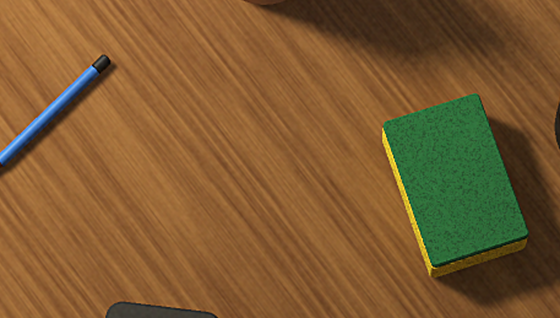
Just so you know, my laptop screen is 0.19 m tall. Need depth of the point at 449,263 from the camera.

That's 1.41 m.

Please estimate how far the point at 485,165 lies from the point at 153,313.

Around 0.22 m.

